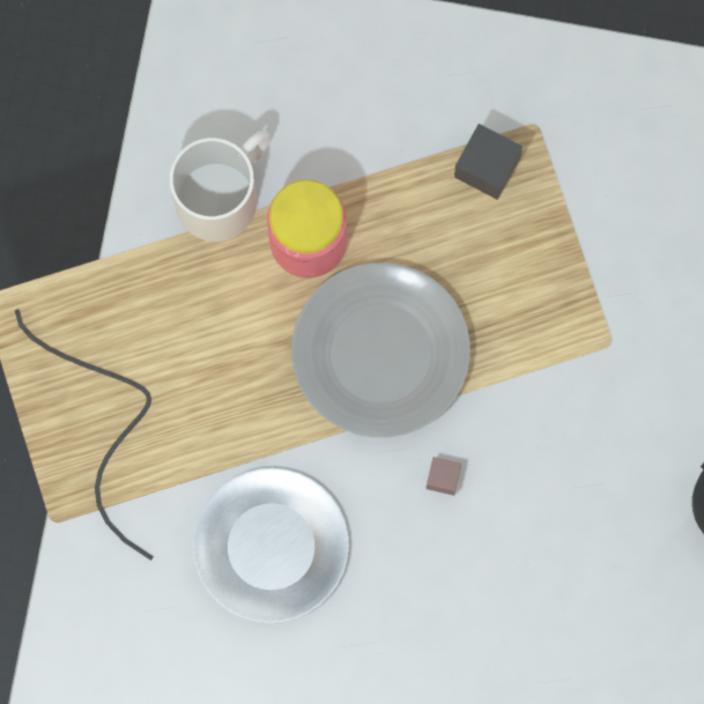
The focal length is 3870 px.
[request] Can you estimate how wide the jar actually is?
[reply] 7 cm
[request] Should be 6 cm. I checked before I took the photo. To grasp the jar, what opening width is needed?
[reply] 6 cm
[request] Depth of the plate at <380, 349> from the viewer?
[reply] 302 cm
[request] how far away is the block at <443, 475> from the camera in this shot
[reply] 299 cm
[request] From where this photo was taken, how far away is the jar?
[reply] 295 cm
